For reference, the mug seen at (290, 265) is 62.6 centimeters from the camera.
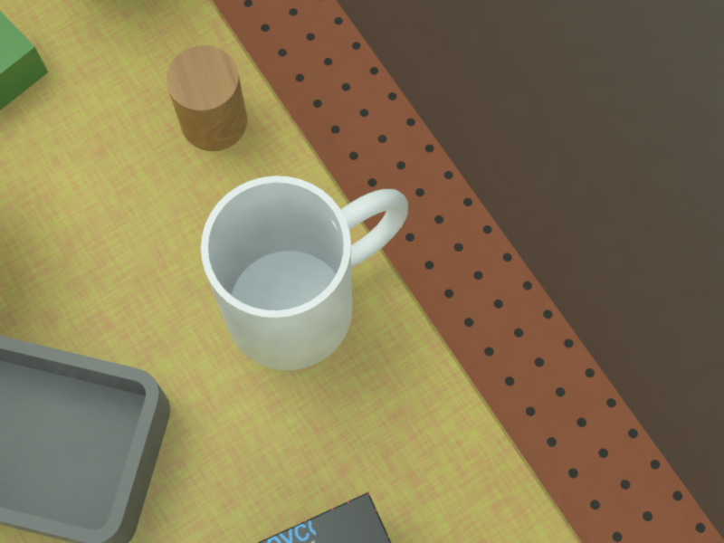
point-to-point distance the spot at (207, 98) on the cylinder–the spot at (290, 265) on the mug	9.4 centimeters
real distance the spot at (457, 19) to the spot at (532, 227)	24.5 centimeters
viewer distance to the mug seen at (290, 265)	62.6 centimeters
